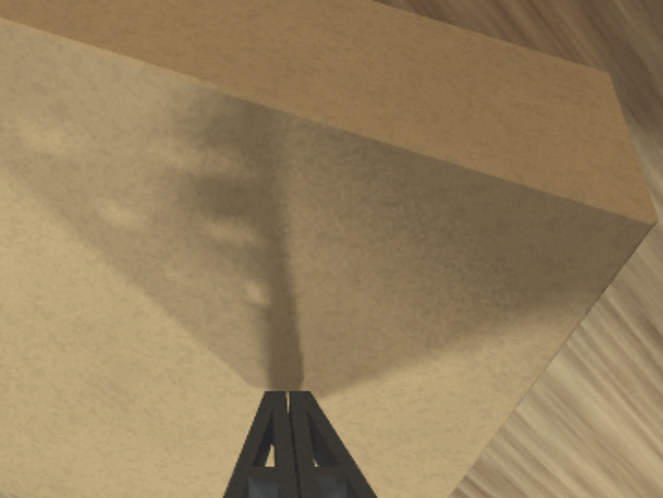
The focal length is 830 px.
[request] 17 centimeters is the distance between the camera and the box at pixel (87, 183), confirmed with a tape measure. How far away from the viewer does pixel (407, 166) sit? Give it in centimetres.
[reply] That's 16 centimeters.
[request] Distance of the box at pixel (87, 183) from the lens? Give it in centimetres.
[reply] That's given as 17 centimeters.
